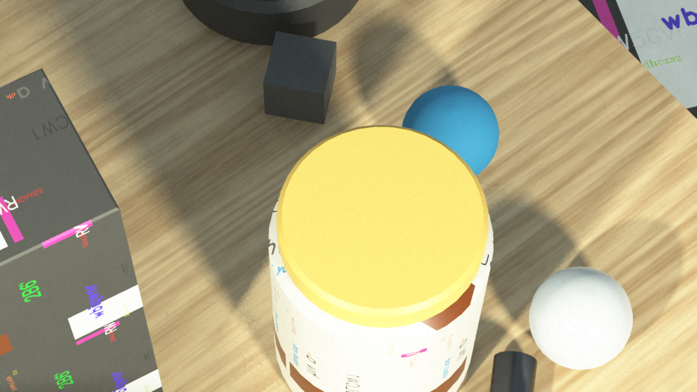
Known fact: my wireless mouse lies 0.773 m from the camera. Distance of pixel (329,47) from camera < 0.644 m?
No.
